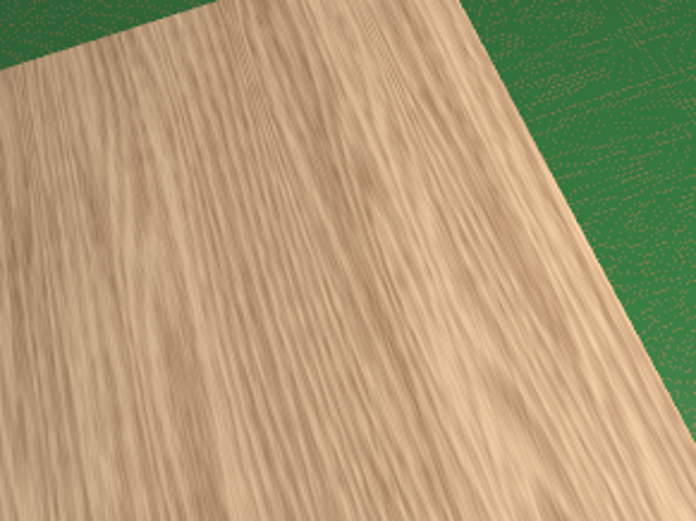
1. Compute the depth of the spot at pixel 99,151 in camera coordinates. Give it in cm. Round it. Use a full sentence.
The spot at pixel 99,151 has a depth from the camera of 39 cm.
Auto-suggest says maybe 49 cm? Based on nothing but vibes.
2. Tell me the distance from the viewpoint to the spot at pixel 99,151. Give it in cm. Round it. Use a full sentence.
Measured from the camera, the spot at pixel 99,151 is 39 cm away.
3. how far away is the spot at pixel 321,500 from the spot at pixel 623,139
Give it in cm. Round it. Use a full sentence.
As the crow flies, the spot at pixel 623,139 to the spot at pixel 321,500 is 131 cm.
